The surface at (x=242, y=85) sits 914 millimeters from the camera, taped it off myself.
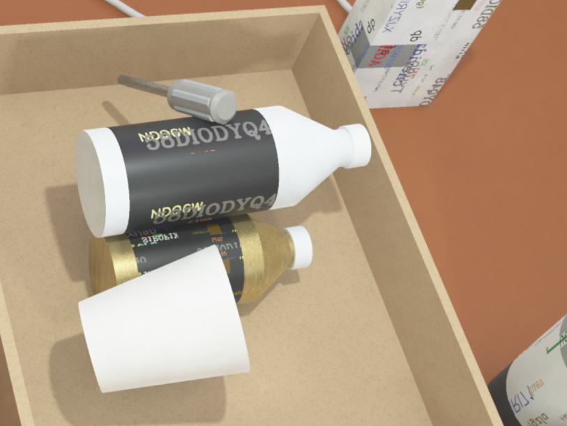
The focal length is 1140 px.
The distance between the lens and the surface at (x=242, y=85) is 914 millimeters.
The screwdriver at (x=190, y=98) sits 739 millimeters from the camera.
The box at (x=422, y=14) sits 846 millimeters from the camera.
